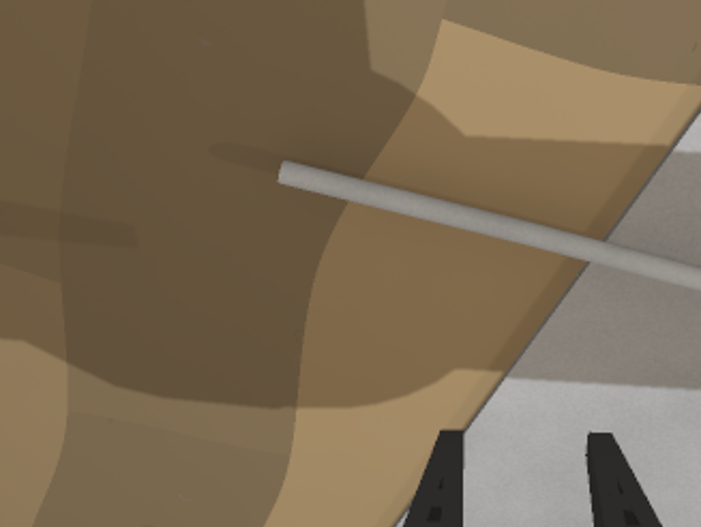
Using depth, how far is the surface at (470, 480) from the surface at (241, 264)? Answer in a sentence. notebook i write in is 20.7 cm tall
The vector from the surface at (470, 480) to the surface at (241, 264) has a length of 7.6 cm.

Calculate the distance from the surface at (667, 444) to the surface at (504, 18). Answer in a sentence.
Going straight from the surface at (667, 444) to the surface at (504, 18) covers 10.6 cm.

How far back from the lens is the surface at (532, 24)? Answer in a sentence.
Seen from the camera, the surface at (532, 24) lies at a depth of 15 cm.

